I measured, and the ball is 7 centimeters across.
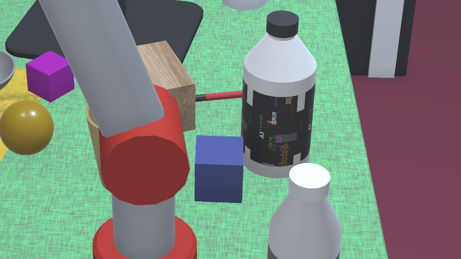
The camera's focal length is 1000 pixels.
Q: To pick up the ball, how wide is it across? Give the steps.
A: Actual size ≈ 7.0 cm (from the question)
Answer: 7.0 cm
